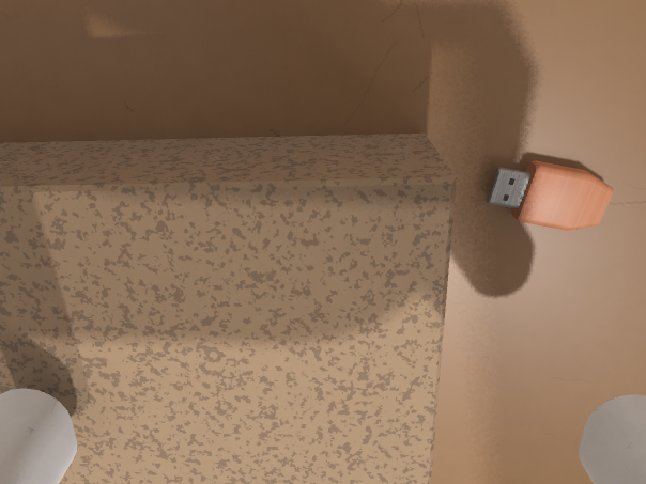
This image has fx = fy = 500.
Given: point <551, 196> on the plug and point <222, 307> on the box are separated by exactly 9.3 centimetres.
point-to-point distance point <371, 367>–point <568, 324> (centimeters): 8.1
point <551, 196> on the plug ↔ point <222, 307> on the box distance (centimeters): 9.3
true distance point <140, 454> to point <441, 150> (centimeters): 11.6
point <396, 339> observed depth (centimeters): 11.5
